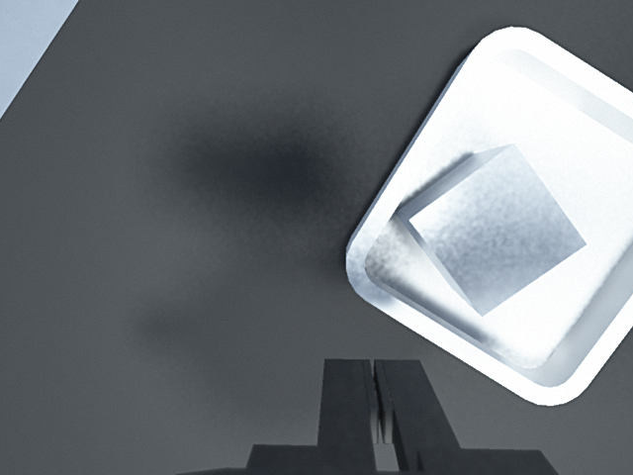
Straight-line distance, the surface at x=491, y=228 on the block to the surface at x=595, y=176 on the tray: 0.069 m.
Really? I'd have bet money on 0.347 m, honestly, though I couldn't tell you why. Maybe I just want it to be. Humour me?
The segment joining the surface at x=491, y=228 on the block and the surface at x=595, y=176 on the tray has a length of 0.069 m.
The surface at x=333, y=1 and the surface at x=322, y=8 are 0.005 m apart.
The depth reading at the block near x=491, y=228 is 0.134 m.
